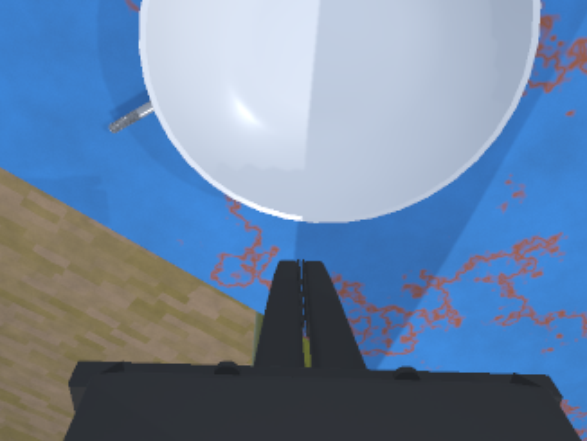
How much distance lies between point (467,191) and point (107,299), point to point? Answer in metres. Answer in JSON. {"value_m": 1.493}
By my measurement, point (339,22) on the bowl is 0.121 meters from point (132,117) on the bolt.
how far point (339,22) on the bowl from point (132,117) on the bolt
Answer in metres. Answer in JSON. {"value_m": 0.121}
